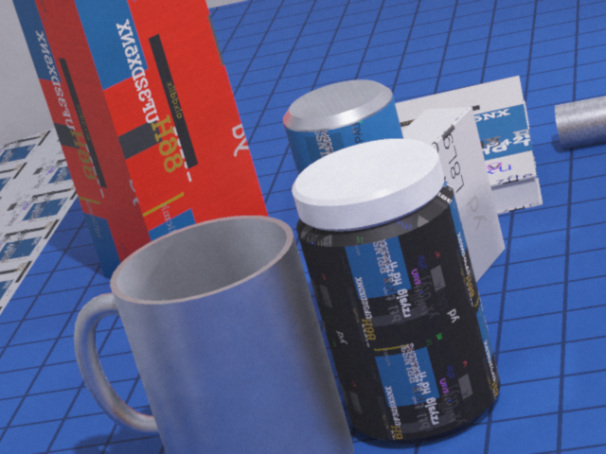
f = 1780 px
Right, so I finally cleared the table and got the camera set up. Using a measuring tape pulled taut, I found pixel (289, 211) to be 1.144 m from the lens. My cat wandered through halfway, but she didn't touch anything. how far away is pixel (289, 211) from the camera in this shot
1.144 m
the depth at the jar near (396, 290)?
approximately 0.8 m
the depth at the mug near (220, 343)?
approximately 0.779 m
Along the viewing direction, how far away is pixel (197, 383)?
approximately 0.788 m
